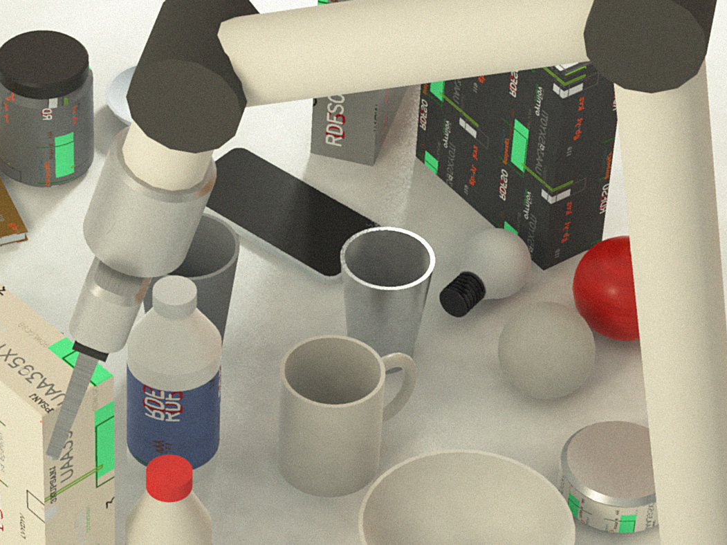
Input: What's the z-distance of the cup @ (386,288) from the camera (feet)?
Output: About 7.5 feet.
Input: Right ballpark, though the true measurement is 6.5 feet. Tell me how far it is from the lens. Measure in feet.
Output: 6.5 feet.
